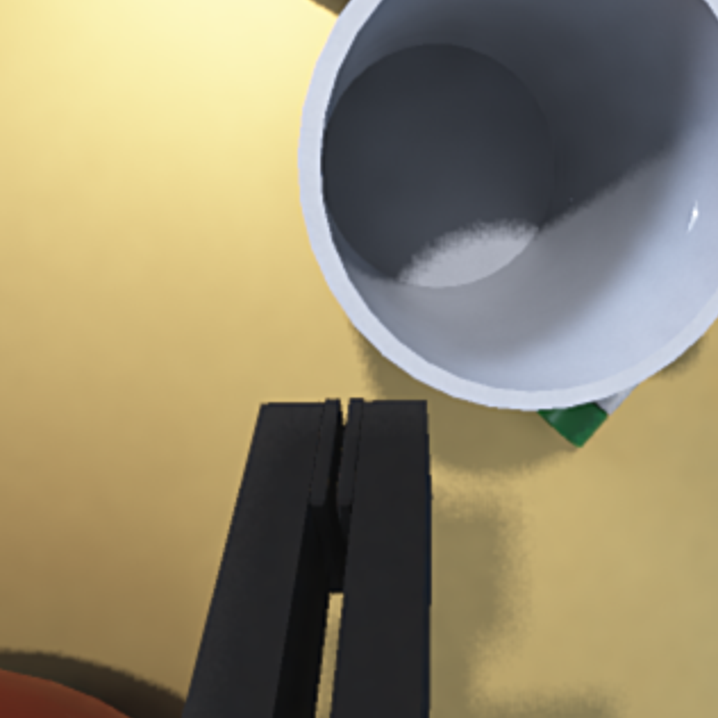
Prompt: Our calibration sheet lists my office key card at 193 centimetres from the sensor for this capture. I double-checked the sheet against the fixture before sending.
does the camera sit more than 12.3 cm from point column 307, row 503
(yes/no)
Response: no

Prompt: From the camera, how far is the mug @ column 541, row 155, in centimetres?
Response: about 20.1 cm

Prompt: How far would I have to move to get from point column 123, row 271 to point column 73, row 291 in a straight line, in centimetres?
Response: about 1.4 cm

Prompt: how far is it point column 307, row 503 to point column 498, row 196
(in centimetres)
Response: about 14.6 cm

